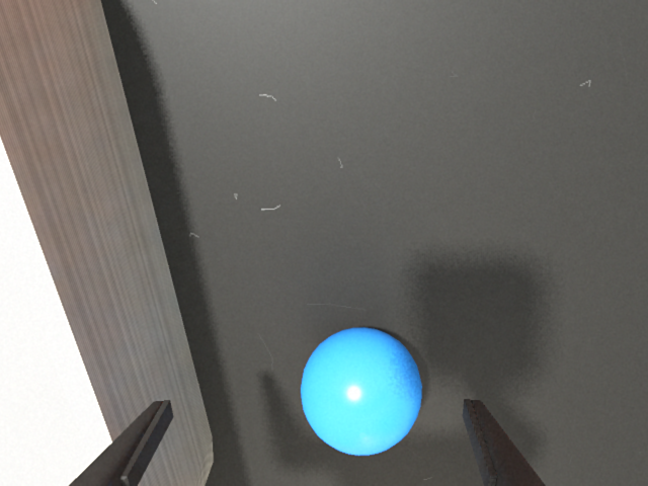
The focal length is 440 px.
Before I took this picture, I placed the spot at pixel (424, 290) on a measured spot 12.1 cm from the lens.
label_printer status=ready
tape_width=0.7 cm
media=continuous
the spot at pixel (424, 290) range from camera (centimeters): 12.1
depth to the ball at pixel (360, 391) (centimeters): 10
